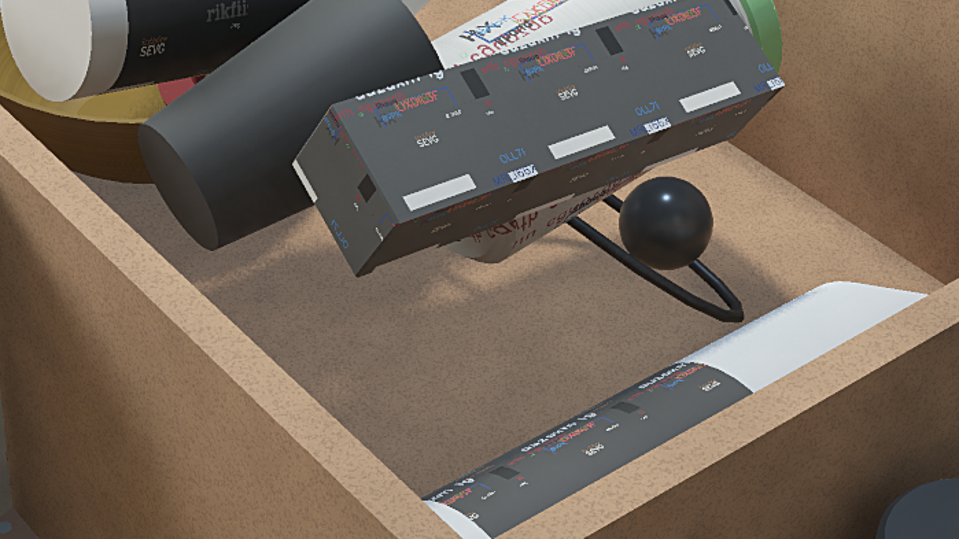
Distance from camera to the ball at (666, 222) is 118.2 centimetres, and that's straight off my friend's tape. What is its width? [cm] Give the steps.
Depth ≈ 118.2 cm (your figure)
Edges: (619, 223), (712, 223)
Size in the image = 712 − 619 = 93 px
Focal length ≈ 2060 px
Actual size = depth × size in the image ÷ focal length = 118.2 × 93 ÷ 2060 = 5.3 cm
